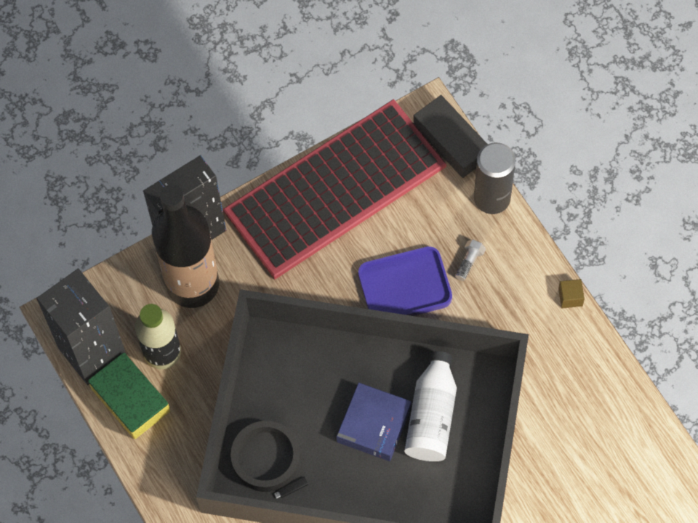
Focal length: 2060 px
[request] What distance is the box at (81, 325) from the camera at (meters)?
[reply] about 2.7m
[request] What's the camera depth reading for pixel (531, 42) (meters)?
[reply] about 4m
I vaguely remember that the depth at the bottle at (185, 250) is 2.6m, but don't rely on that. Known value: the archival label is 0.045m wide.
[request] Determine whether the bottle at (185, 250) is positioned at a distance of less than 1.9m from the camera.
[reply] nope
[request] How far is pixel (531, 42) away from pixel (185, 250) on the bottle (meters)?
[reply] about 1.5m
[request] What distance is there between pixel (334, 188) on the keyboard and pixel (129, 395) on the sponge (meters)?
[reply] about 0.4m
